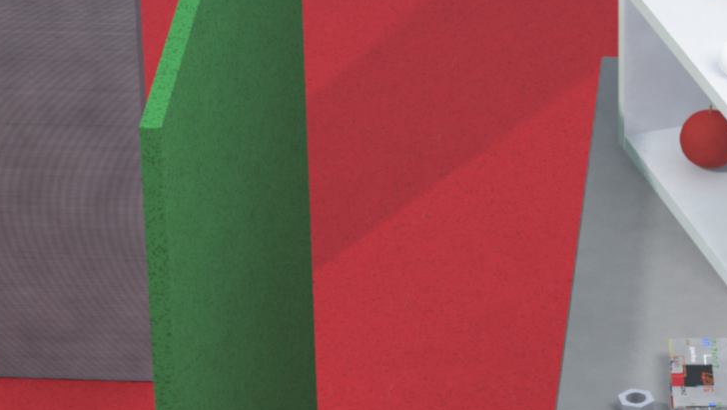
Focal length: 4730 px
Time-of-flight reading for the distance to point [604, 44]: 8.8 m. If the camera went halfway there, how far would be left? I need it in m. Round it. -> 4.4 m
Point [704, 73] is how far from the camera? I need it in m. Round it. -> Approximately 6.2 m
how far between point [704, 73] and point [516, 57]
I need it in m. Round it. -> Approximately 2.6 m
